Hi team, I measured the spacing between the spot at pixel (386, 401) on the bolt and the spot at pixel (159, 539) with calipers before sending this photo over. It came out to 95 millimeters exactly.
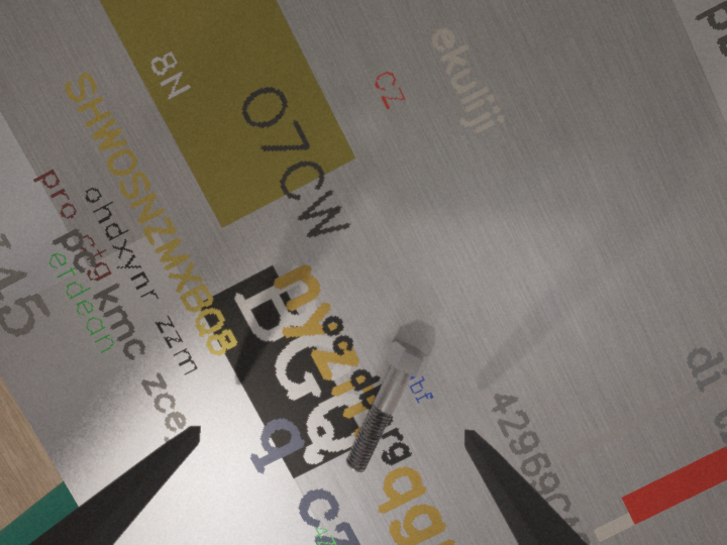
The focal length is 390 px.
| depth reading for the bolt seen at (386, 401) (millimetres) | 122 |
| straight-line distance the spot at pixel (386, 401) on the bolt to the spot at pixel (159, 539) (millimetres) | 95 |
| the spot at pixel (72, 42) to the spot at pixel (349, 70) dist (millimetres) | 89 |
